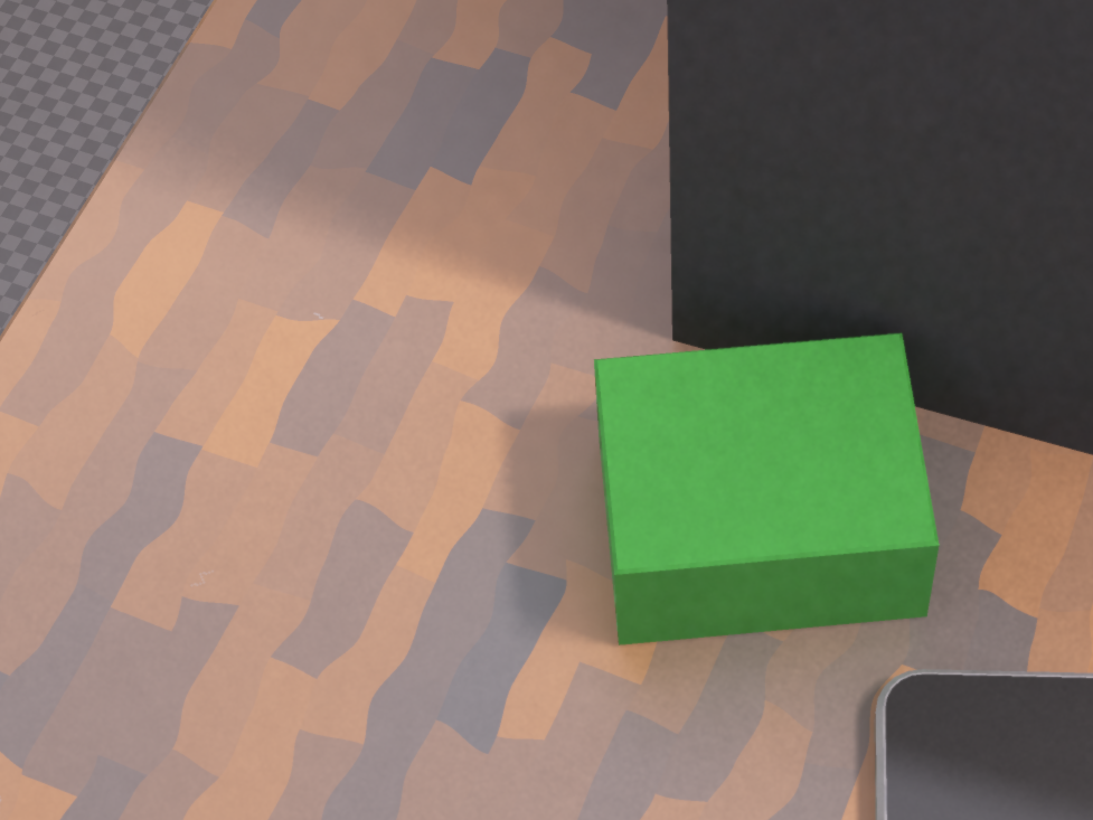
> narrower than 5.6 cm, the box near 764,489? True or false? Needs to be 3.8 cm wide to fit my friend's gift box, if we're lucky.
false
